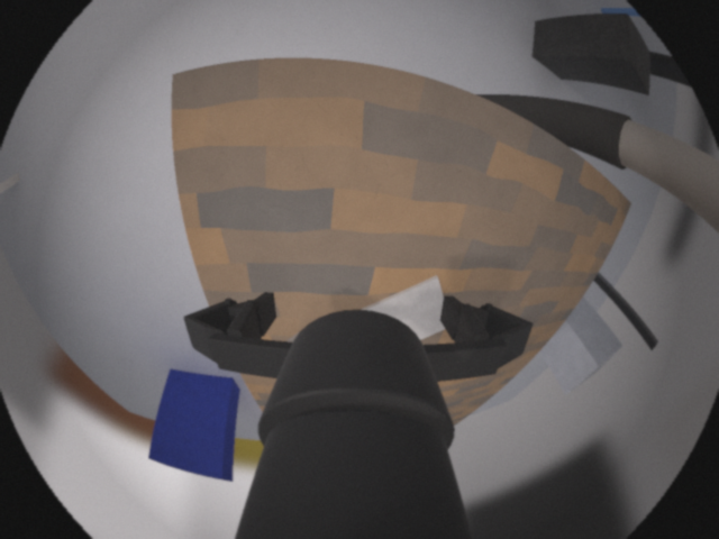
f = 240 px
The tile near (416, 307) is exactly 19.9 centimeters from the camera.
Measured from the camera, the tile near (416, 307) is 19.9 centimeters away.
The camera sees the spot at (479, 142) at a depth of 12.2 centimeters.
